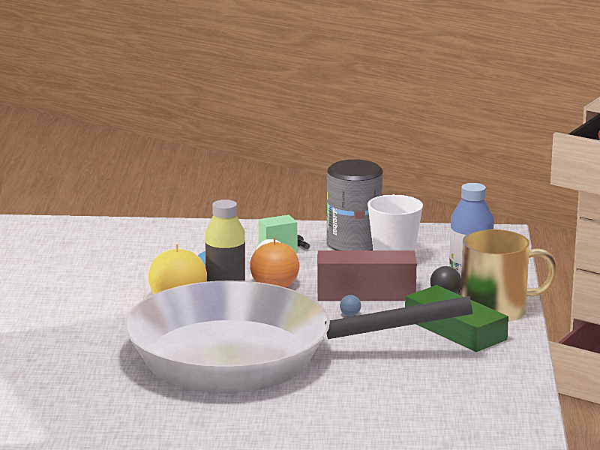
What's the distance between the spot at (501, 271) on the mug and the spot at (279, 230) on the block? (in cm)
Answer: 34cm
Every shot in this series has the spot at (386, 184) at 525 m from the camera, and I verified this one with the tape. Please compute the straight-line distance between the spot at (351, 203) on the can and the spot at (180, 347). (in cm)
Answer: 37cm
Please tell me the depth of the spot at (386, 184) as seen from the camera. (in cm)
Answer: It looks closer to 525cm, so I'd double-check that 525 m.
